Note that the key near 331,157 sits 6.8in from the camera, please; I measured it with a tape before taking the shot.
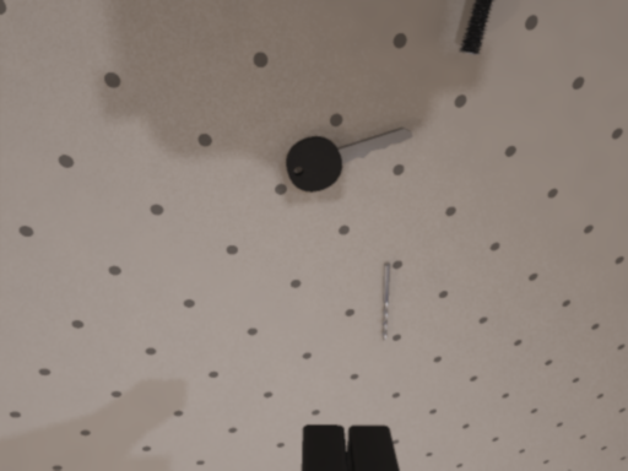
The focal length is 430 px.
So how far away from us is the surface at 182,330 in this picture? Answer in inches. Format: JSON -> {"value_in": 8.3}
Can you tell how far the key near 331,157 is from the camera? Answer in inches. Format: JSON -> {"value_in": 6.8}
